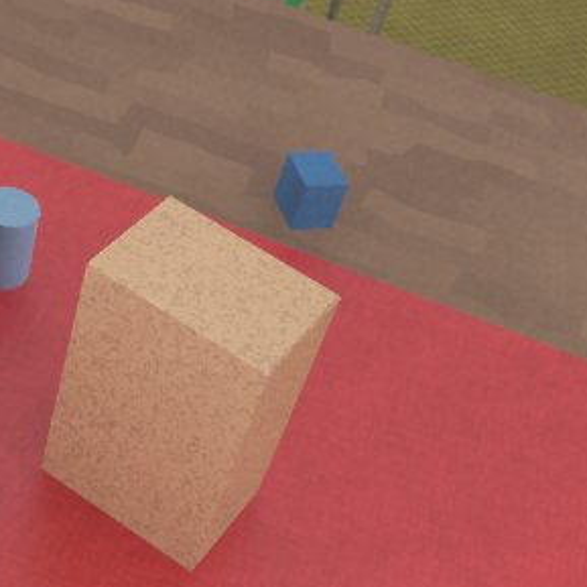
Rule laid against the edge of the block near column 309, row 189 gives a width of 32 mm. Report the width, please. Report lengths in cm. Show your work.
Physical size = 3.2 cm, as given
There's nothing to calculate: the width is 3.2 cm.
